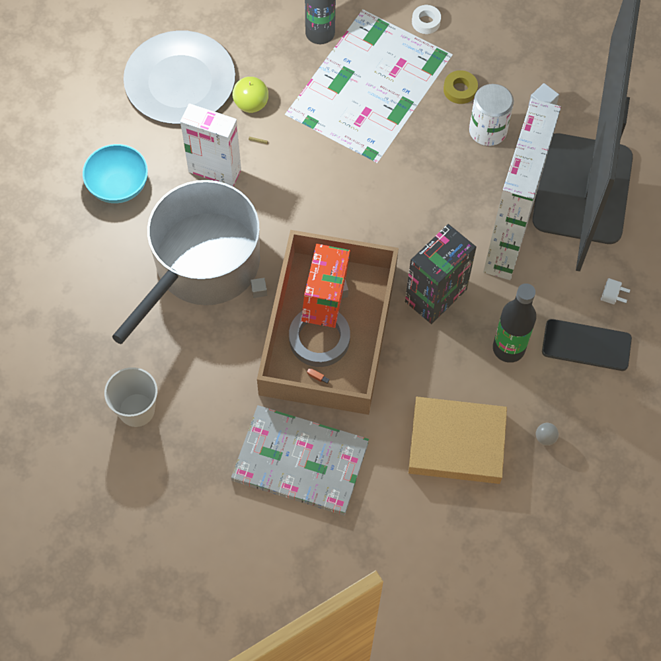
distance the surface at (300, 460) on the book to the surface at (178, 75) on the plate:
0.85 m.
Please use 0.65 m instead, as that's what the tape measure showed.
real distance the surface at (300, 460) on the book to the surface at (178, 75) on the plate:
0.65 m.
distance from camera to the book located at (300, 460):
1.87 m.
